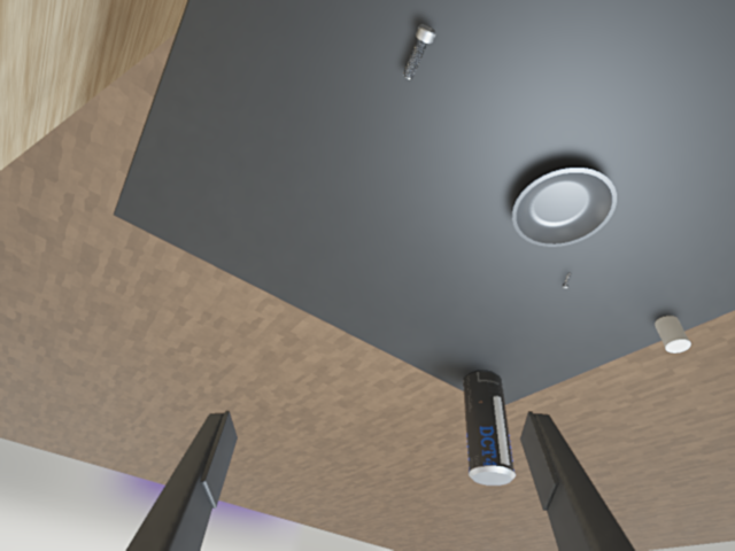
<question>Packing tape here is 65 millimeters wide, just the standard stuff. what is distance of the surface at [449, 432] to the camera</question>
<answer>2593 millimeters</answer>
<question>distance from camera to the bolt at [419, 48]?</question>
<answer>287 millimeters</answer>
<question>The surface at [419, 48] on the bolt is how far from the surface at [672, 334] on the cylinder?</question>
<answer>396 millimeters</answer>
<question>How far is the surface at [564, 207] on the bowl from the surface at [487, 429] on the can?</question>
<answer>288 millimeters</answer>
